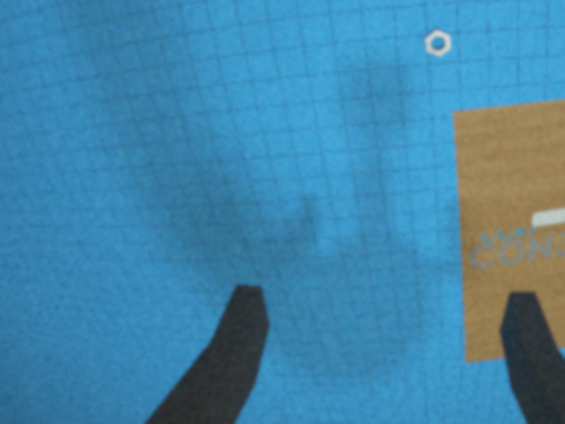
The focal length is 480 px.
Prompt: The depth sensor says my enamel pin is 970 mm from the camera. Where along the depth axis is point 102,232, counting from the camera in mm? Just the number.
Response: 376

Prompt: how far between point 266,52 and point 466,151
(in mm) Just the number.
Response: 133

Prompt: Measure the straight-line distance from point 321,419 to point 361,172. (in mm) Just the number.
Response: 325

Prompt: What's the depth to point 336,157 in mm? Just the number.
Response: 292

